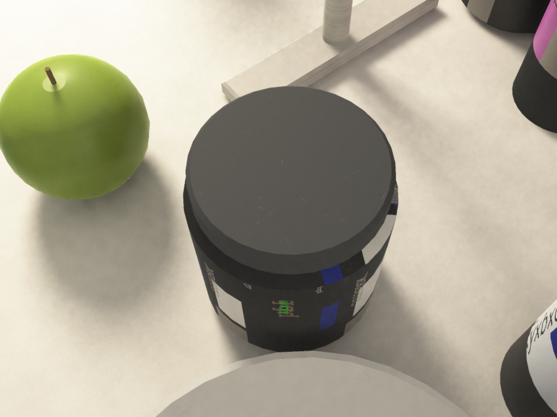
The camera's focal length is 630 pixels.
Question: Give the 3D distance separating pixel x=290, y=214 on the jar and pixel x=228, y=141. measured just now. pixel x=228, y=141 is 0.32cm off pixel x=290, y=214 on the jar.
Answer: 0.32cm can't be right. It looks like about 4.2cm.

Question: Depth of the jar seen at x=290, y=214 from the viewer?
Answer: Approx. 23.6cm.

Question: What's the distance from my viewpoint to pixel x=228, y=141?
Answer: Approx. 25.3cm.

